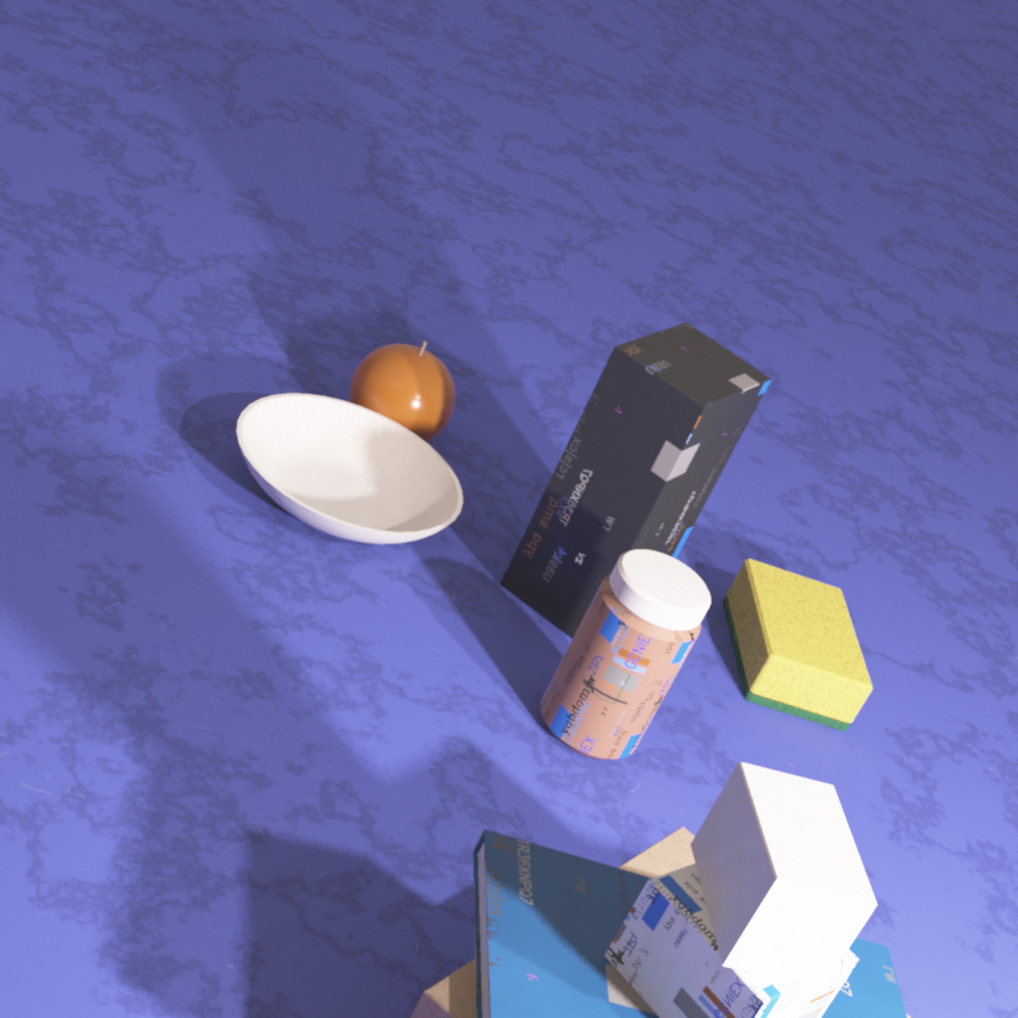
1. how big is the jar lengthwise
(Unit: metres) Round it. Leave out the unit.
0.12
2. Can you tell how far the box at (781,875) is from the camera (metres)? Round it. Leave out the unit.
0.77
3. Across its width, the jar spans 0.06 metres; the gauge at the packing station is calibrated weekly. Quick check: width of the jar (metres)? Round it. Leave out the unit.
0.06
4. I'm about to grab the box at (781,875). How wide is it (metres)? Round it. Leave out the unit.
0.07
